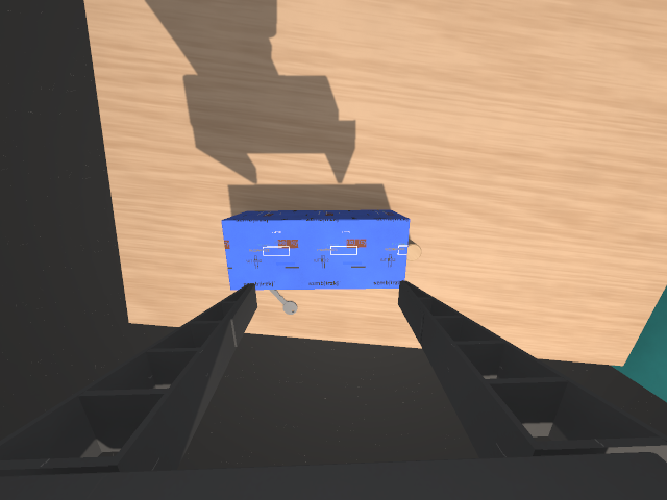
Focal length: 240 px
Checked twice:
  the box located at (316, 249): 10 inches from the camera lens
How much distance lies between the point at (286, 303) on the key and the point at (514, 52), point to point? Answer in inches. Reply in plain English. A string stretched from the point at (286, 303) on the key to the point at (514, 52) would measure 16.8 inches.
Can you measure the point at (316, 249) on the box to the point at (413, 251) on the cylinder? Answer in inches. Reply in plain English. Measured in 3D, the distance from the point at (316, 249) on the box to the point at (413, 251) on the cylinder is 5 inches.
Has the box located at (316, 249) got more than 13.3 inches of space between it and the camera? No.
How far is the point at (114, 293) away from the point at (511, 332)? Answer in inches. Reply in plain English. The Euclidean distance from the point at (114, 293) to the point at (511, 332) measures 61.7 inches.
